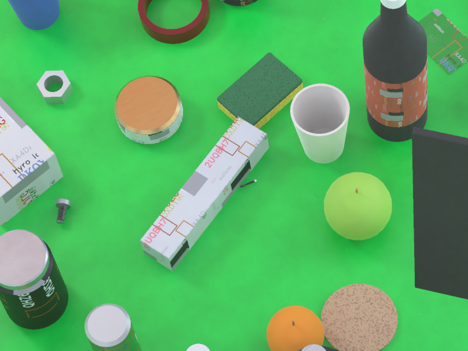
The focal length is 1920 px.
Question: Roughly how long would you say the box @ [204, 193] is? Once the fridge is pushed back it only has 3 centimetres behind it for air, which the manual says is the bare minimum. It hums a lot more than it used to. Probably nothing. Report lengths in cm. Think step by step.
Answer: Depth ≈ 236.8 cm
Opposite edges: (153, 259), (256, 127)
Size in pixels = √((256 − 153)² + (259 − 127)²) = 167 px
True size = depth × size in pixels ÷ focal length = 236.8 × 167 ÷ 1920 = 20.6 cm
